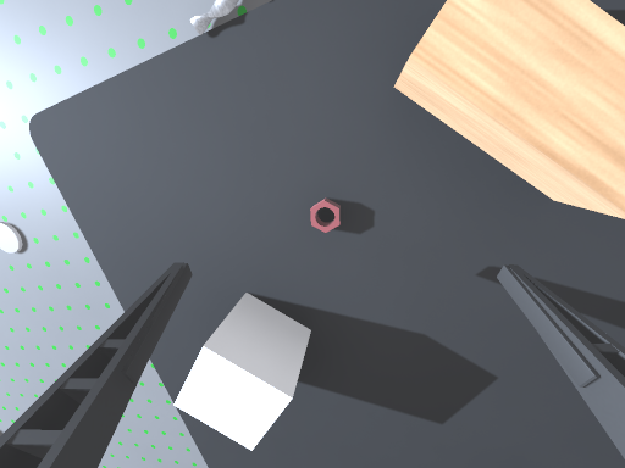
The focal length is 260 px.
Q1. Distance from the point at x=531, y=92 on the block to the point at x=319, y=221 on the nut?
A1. 3.2 inches

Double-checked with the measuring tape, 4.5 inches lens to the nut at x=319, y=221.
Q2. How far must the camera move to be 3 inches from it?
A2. 1.5 inches

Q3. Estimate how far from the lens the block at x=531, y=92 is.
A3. 2.5 inches

